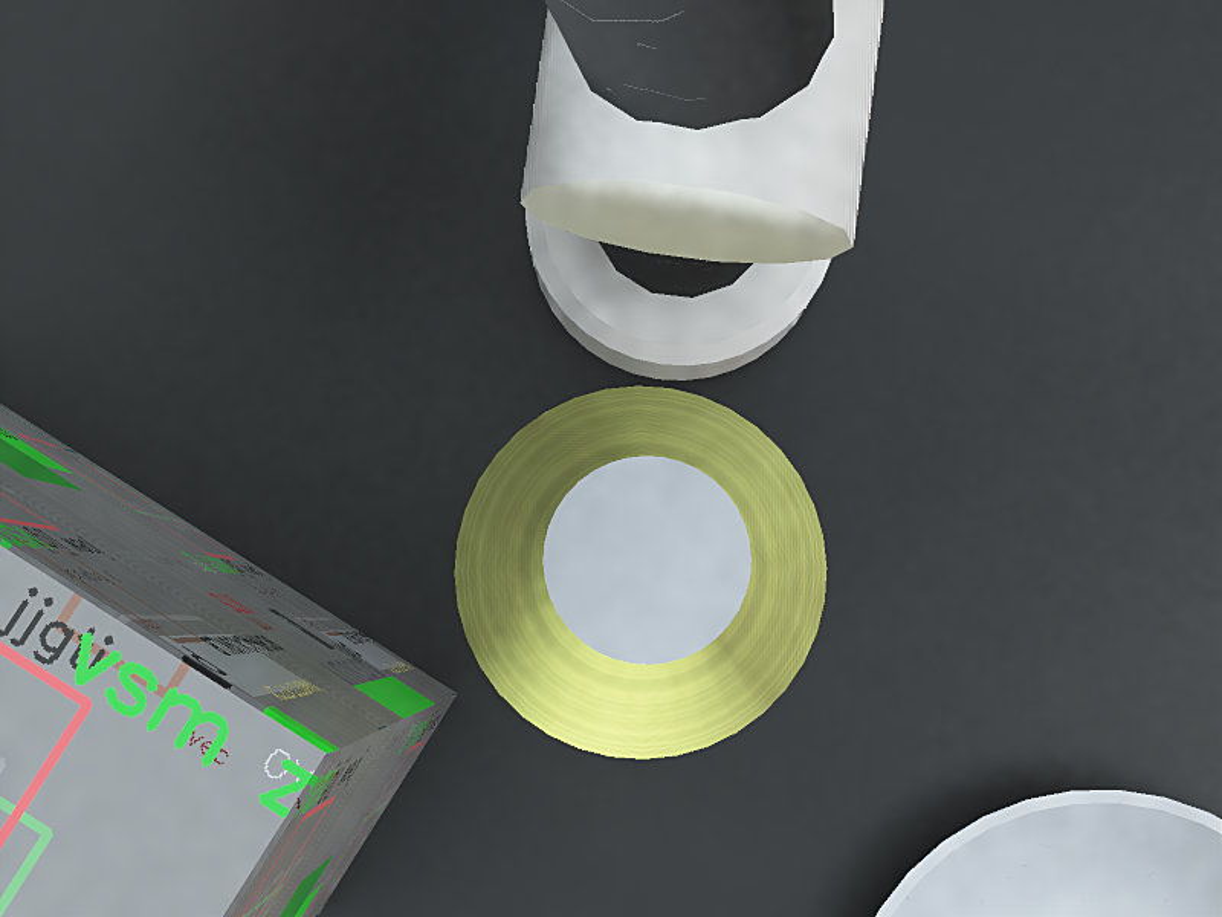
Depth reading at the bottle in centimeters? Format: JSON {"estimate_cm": 27}
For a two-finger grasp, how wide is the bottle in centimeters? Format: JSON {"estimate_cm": 6.4}
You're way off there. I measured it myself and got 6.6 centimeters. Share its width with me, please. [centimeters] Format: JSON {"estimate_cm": 6.6}
